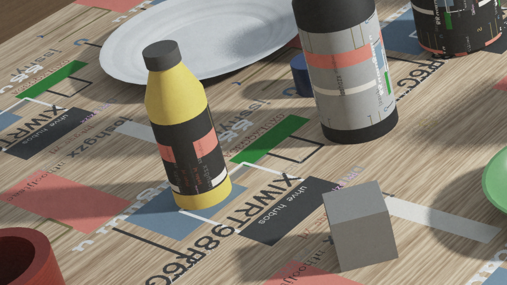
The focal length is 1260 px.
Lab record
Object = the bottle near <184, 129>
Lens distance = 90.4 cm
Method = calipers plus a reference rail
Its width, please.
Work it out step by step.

Distance from the camera = 90.4 cm, as given
Endpoints: (153, 133), (211, 116)
Span in the image = sqrt((211 - 153)^2 + (133 - 116)^2) = 60 px
Actual span = distance from the camera * span in the image / focal length = 90.4 * 60 / 1260 = 4.3 cm
